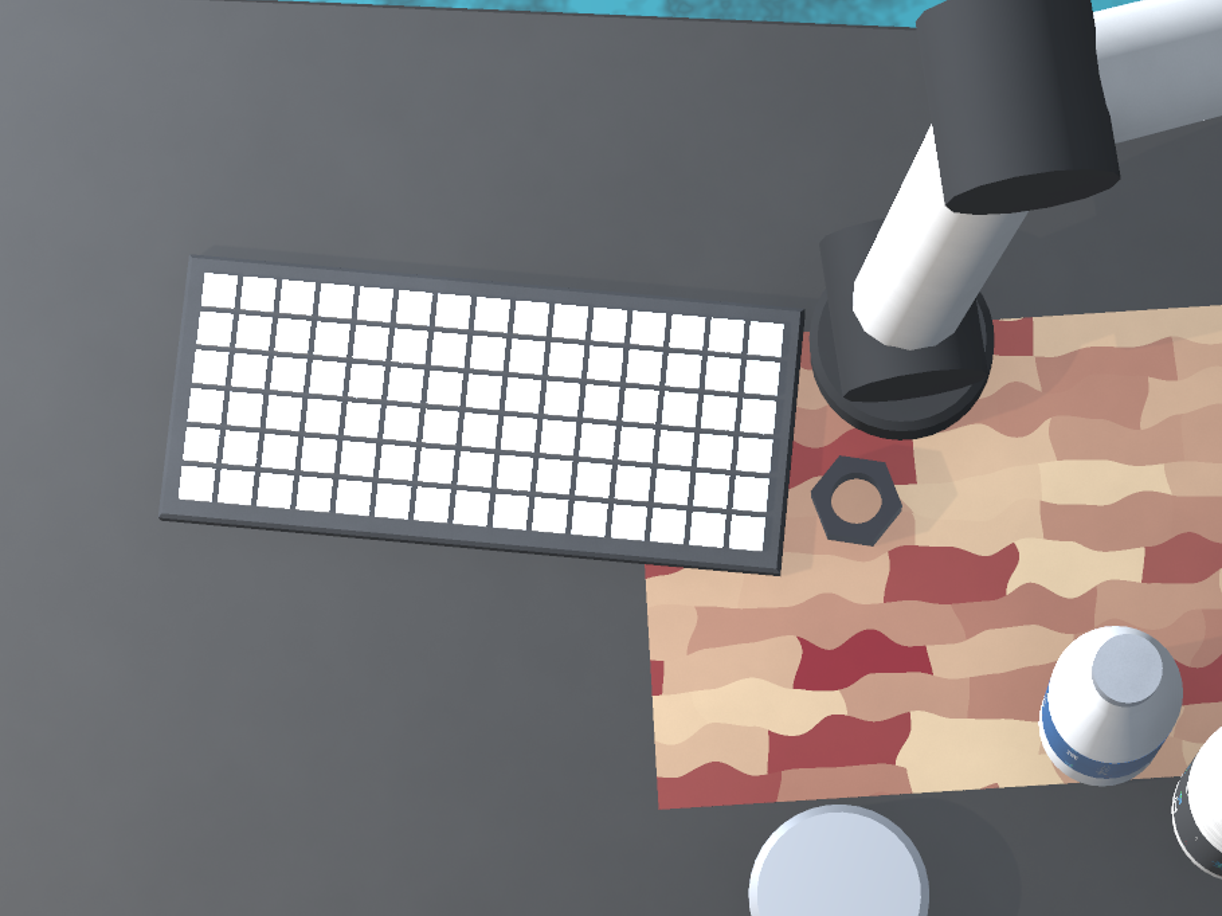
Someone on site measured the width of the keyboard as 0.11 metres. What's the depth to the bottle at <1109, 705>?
1.77 metres.
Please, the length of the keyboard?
It's 0.25 metres long.
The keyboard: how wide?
0.11 metres wide.
